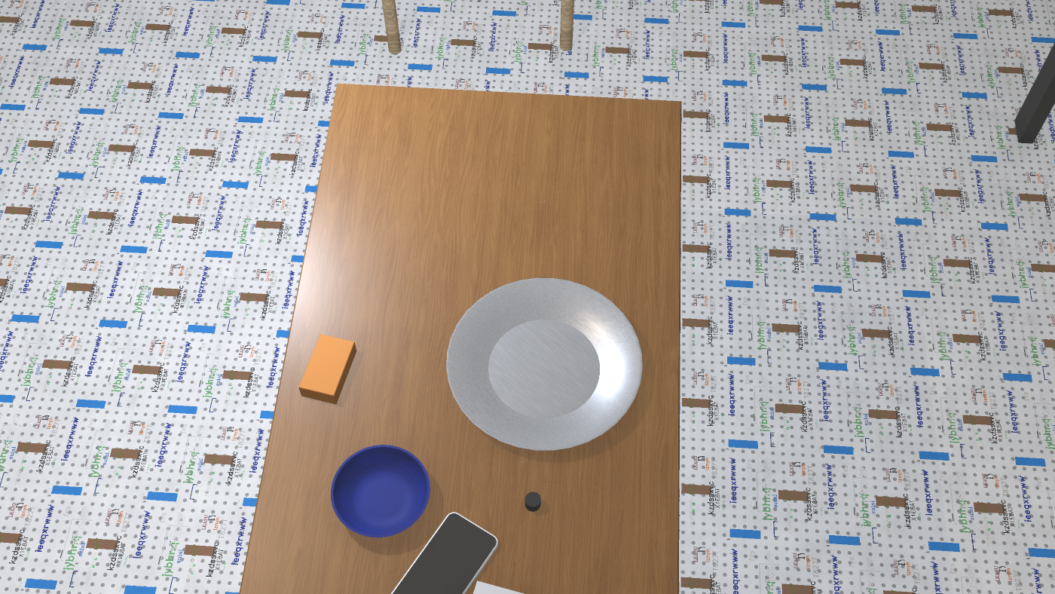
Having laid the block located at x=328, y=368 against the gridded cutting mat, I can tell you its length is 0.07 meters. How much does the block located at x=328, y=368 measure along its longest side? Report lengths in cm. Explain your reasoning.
Actual size ≈ 7.0 cm (given)
Answer: 7.0 cm
